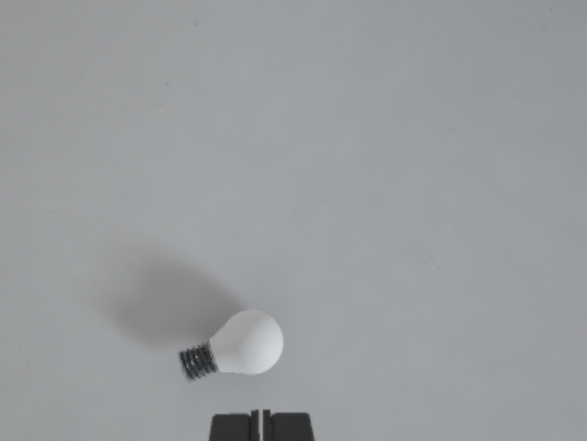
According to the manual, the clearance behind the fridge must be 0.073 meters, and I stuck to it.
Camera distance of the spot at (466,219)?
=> 0.19 meters
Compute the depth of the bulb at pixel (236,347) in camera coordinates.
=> 0.15 meters
